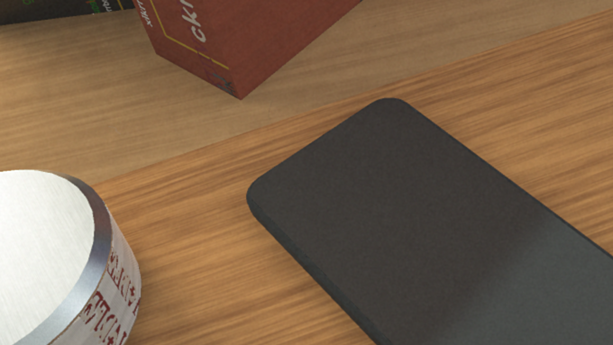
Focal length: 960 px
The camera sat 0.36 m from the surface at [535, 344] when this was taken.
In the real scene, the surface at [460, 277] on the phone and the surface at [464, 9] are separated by 0.192 m, point to point.
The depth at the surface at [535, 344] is 0.36 m.
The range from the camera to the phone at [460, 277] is 0.389 m.
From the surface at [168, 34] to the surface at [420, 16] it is 0.14 m.
